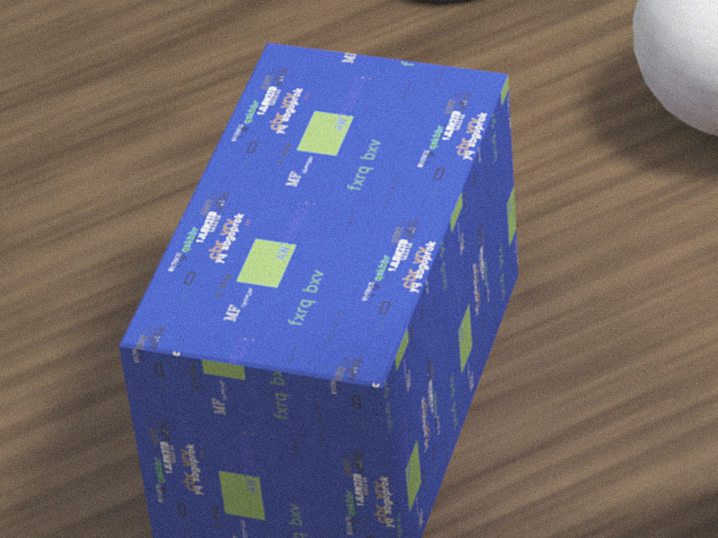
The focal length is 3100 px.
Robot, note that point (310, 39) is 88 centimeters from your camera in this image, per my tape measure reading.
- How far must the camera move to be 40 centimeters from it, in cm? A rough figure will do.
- 48 centimeters.
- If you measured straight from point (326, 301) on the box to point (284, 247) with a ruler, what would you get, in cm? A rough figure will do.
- 2 centimeters.
